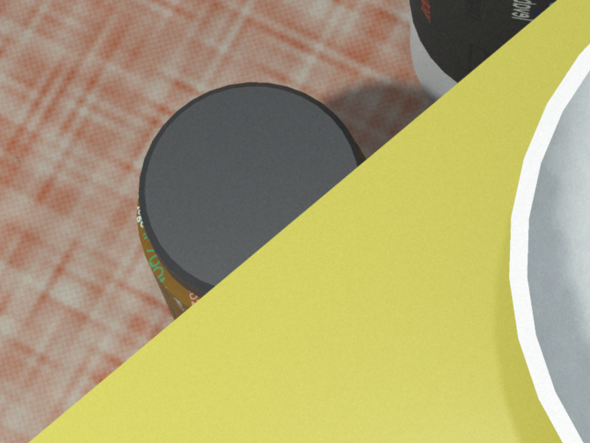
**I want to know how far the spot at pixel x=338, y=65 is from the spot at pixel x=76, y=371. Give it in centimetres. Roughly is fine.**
The vector from the spot at pixel x=338, y=65 to the spot at pixel x=76, y=371 has a length of 14cm.

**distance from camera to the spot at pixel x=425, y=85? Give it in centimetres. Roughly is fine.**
The camera sees the spot at pixel x=425, y=85 at a depth of 72cm.

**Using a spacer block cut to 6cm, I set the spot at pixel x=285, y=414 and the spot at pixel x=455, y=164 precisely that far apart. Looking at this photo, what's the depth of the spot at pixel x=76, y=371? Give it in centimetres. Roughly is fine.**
The distance from the camera to the spot at pixel x=76, y=371 is 72cm.

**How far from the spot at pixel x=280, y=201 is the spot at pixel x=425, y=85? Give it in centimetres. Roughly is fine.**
Going straight from the spot at pixel x=425, y=85 to the spot at pixel x=280, y=201 covers 15cm.

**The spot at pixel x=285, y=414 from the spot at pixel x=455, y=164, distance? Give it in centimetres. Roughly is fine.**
A string stretched from the spot at pixel x=285, y=414 to the spot at pixel x=455, y=164 would measure 6cm.

